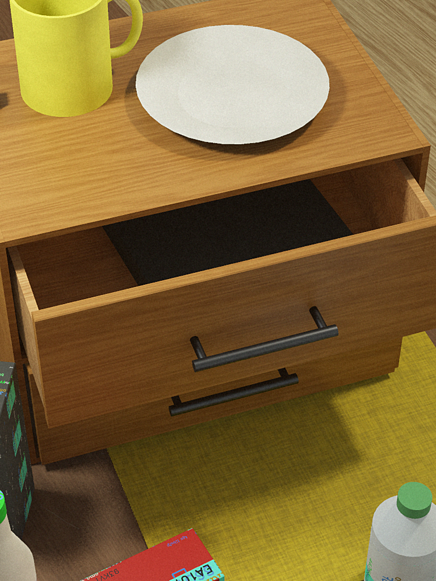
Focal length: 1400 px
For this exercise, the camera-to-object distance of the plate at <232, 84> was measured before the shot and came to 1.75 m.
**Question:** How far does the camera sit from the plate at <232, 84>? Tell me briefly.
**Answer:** Depth: 1.75 m.

